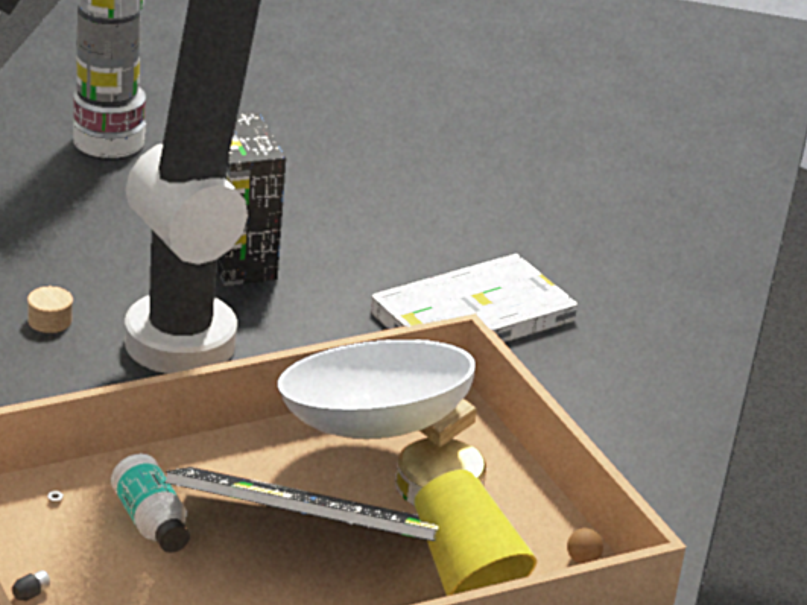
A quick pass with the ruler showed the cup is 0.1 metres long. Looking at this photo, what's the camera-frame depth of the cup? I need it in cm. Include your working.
Physical size ≈ 10.0 cm, as given
Edges: (454, 472), (493, 584)
Apparent size = √((493 − 454)² + (584 − 472)²) = 119 px
Focal length ≈ 2330 px
Depth = focal length × physical size ÷ apparent size = 2330 × 10.0 ÷ 119 = 195.8 cm
